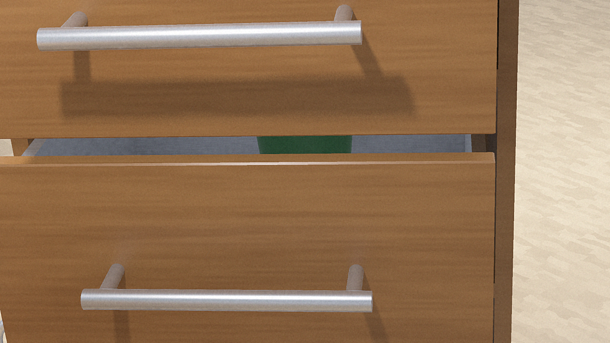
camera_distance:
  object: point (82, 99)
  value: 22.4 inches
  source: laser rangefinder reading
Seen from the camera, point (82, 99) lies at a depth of 22.4 inches.
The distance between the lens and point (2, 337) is 43.6 inches.
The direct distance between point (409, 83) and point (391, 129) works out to 1 inch.
